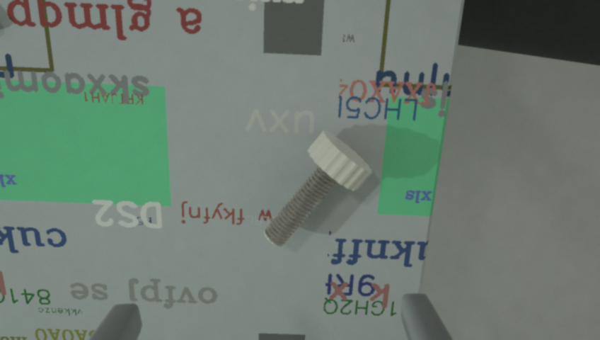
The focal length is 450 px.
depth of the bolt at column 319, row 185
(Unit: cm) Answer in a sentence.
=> The camera depth at the bolt at column 319, row 185 is 20 centimetres.
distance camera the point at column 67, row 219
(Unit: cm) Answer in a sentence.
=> The range from the camera to the point at column 67, row 219 is 22.5 centimetres.
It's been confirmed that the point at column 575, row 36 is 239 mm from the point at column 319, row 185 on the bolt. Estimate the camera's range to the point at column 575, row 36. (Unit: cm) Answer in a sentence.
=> The distance from the camera to the point at column 575, row 36 is 31.3 centimetres.
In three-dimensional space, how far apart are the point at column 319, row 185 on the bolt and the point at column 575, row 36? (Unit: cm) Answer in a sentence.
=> The segment joining the point at column 319, row 185 on the bolt and the point at column 575, row 36 has a length of 23.9 centimetres.
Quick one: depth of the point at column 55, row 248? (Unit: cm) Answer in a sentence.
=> The point at column 55, row 248 is at a depth of 23 centimetres.
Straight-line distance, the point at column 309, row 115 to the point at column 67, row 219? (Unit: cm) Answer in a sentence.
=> Taking depth into account, the point at column 309, row 115 and the point at column 67, row 219 are 13.3 centimetres apart.
